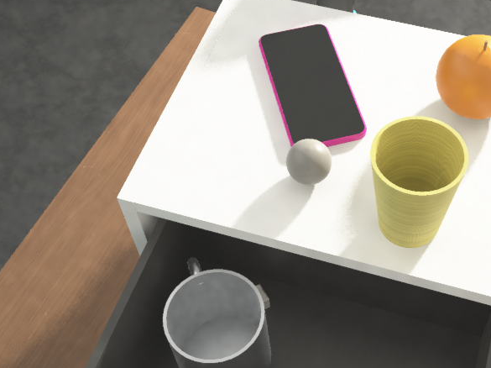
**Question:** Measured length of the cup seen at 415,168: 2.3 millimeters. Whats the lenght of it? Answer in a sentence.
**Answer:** That 2.3 millimeters doesn't fit this picture. I'd estimate 106 millimeters.

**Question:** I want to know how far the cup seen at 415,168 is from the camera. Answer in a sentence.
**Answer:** Its depth is about 660 millimeters.

